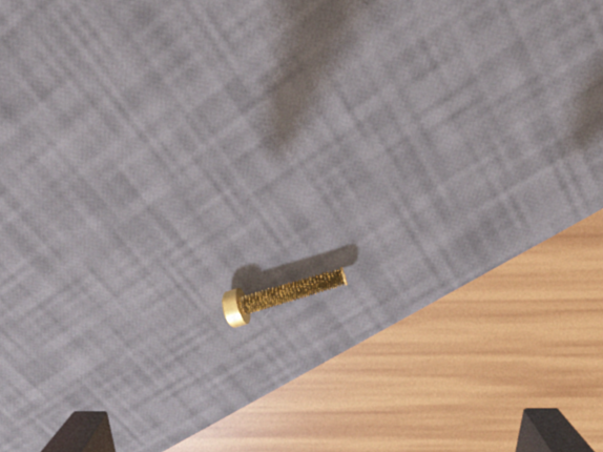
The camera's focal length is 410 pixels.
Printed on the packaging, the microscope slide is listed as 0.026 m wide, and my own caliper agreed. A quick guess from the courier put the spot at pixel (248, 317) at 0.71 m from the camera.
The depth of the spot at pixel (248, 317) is 0.17 m.
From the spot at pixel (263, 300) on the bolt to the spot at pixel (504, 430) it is 0.136 m.
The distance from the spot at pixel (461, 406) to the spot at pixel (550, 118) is 0.132 m.
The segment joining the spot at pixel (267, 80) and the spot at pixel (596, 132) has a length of 0.123 m.
